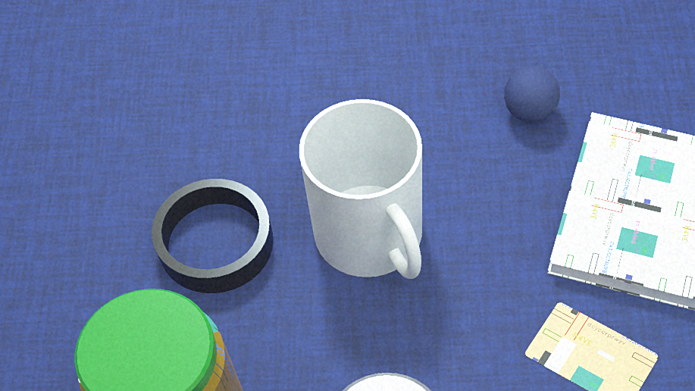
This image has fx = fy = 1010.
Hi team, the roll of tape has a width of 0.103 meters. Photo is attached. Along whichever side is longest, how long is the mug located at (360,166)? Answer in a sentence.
The span of the mug located at (360,166) along its longest direction is 0.154 meters.
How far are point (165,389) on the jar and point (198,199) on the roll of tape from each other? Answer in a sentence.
In the real scene, point (165,389) on the jar and point (198,199) on the roll of tape are separated by 0.305 meters, point to point.
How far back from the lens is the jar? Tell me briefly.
Measured from the camera, the jar is 0.679 meters away.
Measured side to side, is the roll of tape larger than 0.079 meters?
yes
